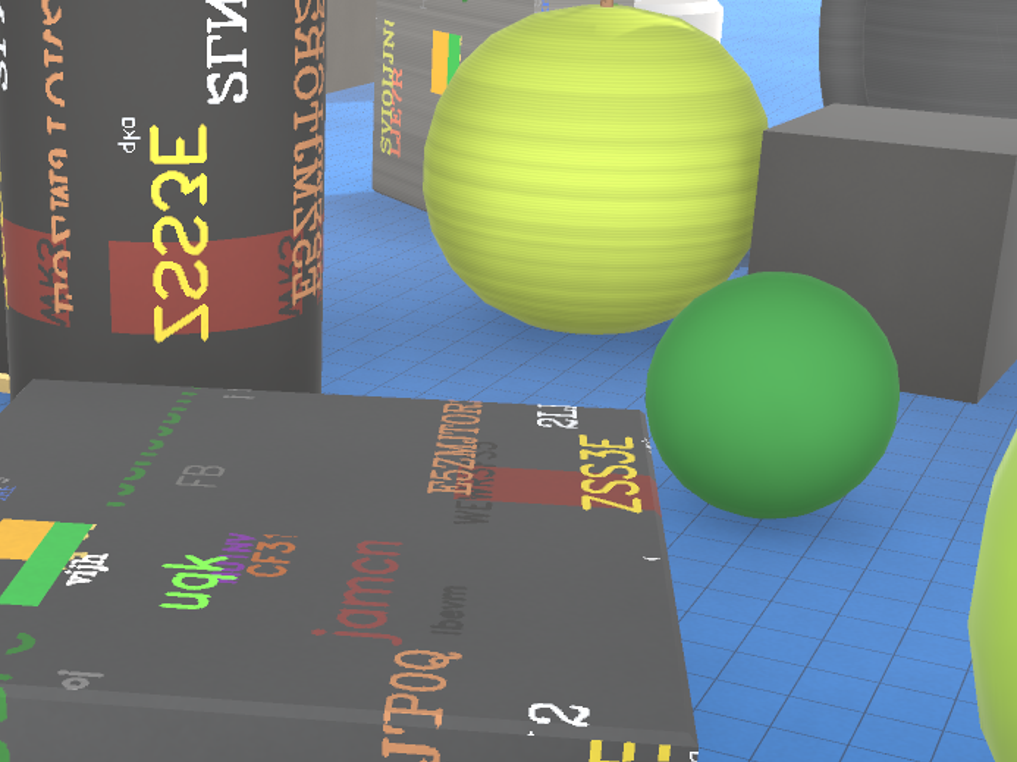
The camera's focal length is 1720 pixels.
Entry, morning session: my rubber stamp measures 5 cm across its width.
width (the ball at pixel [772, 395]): 3 cm
